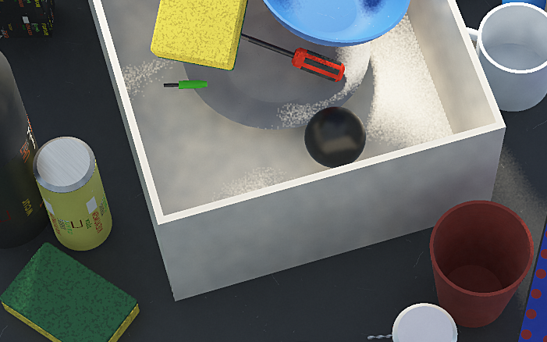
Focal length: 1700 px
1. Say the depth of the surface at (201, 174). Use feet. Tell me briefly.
Maybe 5.2 feet.
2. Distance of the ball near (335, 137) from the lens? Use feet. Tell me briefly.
Depth: 5 feet.
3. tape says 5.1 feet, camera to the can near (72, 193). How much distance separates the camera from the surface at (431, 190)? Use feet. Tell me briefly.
That's 5.2 feet.
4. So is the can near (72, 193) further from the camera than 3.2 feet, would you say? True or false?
True
